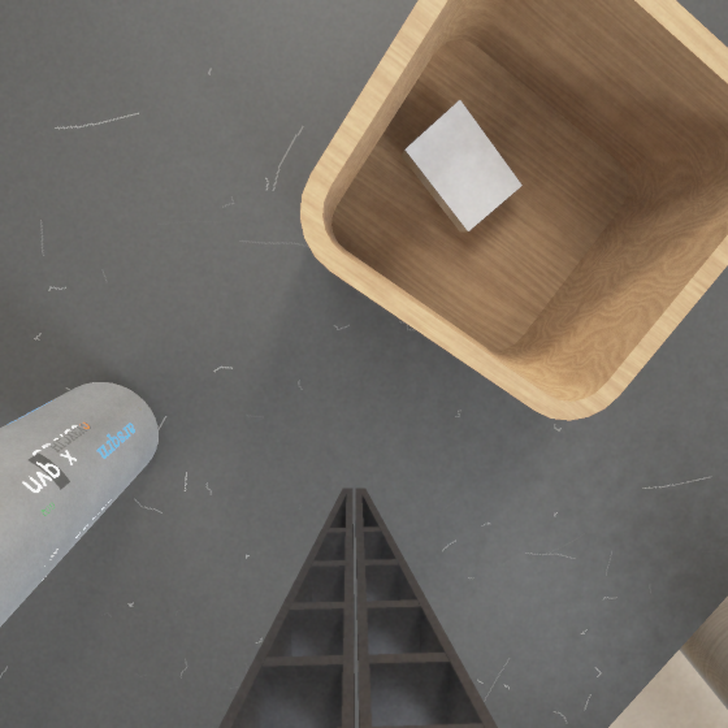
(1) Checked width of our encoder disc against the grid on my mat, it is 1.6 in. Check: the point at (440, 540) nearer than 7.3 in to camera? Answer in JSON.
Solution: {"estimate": false}
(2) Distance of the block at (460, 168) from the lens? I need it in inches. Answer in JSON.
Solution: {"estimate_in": 8.4}
